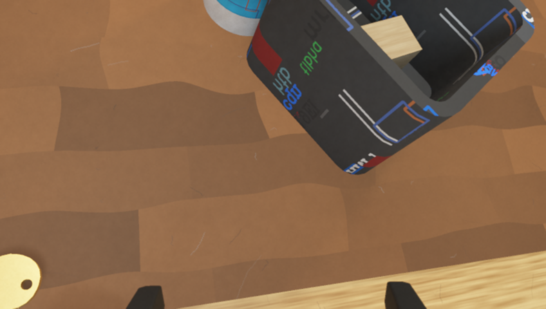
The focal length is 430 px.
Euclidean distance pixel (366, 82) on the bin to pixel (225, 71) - 0.081m
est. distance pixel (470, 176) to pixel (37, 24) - 0.237m
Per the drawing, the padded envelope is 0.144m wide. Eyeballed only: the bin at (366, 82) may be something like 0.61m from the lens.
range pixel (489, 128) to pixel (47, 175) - 0.239m
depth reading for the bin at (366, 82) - 0.168m
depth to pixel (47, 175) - 0.177m
